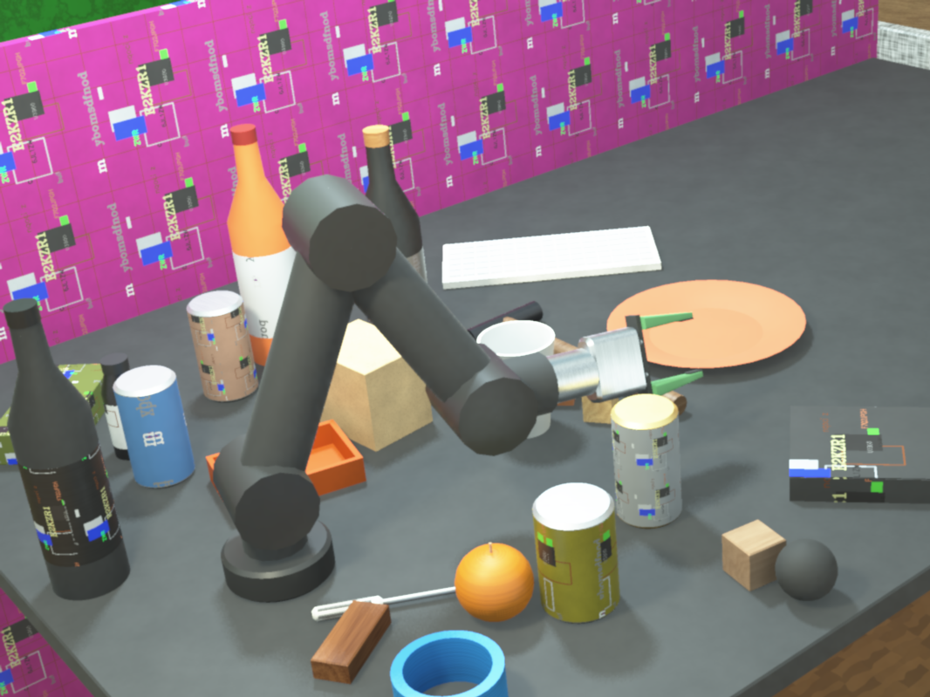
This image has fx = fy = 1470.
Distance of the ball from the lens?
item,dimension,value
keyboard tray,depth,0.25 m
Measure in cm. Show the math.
Real size ~ 5.4 cm
Edges: (776, 569), (837, 569)
Apparent size = 837 - 776 = 61 px
Depth = focal length * real size / apparent size = 1470 * 5.4 / 61 = 130.1 cm
